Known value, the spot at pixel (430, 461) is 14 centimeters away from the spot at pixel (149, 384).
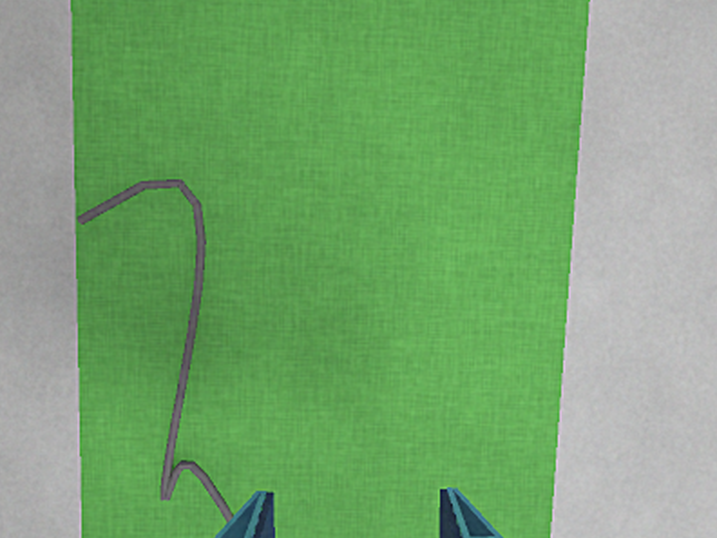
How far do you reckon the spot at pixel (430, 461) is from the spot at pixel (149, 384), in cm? It comes to 14 centimeters.
